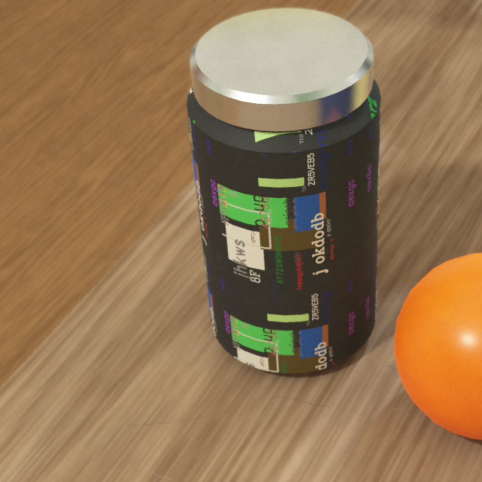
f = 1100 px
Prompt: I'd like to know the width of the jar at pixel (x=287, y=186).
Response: 2.7 in

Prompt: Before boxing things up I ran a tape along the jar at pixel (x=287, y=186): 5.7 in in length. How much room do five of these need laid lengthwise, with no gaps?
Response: 28.5 in

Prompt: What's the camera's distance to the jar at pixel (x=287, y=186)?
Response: 15.2 in

